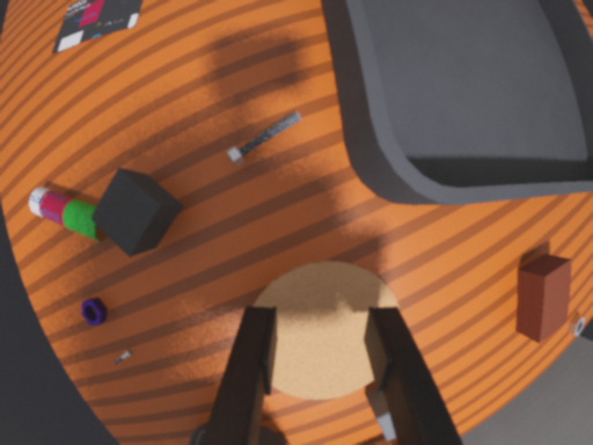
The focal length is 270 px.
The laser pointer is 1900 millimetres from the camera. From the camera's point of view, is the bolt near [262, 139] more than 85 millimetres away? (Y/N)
Y.
